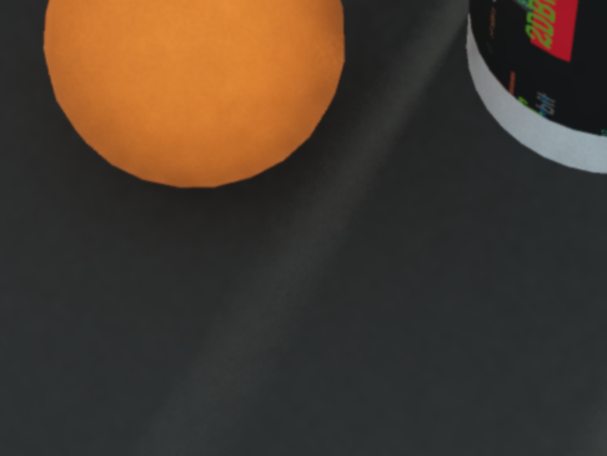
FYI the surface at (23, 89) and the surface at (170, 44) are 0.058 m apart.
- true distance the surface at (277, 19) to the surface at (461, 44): 0.059 m
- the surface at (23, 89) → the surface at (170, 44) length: 0.058 m
